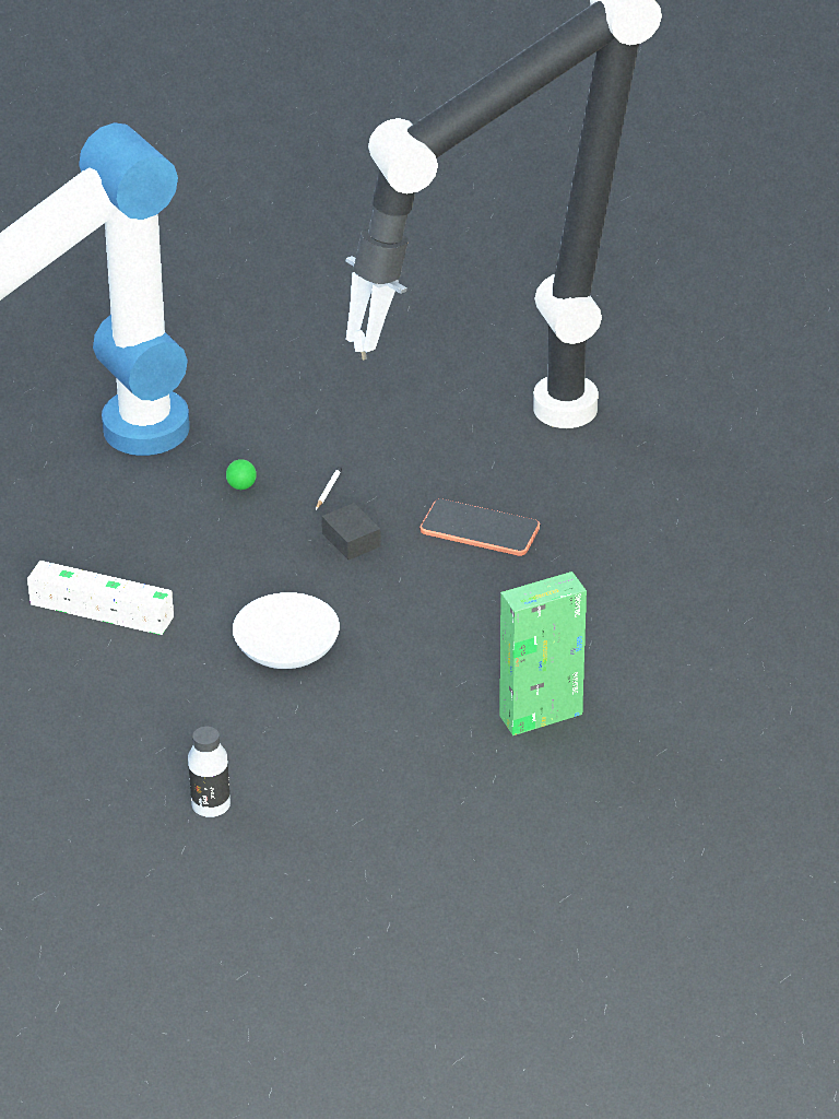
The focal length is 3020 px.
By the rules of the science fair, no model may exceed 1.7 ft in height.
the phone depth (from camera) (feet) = 13
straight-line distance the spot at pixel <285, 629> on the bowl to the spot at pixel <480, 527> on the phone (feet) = 1
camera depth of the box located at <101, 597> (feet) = 12
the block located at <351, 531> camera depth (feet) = 13
